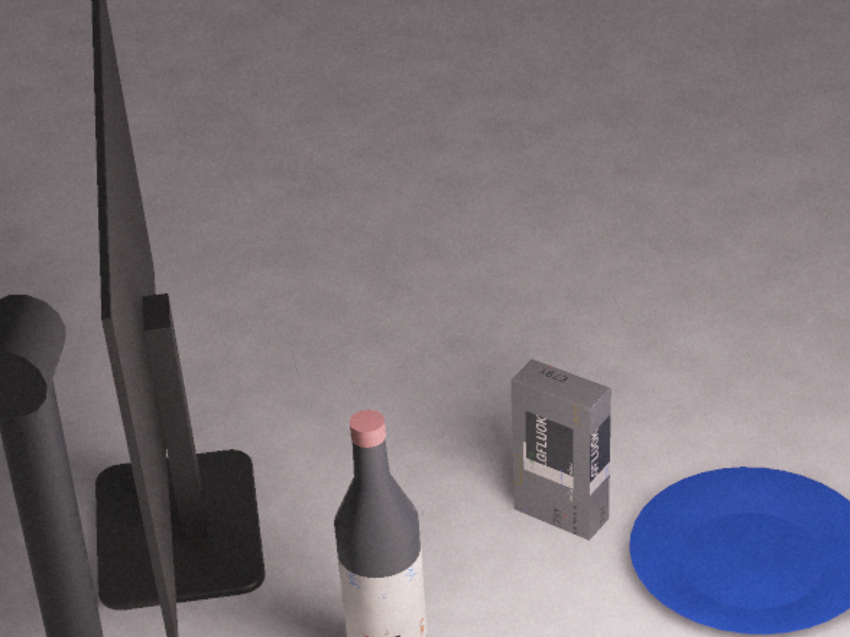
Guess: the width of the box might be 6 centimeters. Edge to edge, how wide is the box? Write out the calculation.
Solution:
Depth ~ 193.9 cm
Endpoints: (513, 449), (609, 449)
Size in the image = 609 - 513 = 96 px
Focal length ~ 1960 px
Physical size = depth * size in the image / focal length = 193.9 * 96 / 1960 = 9.5 cm
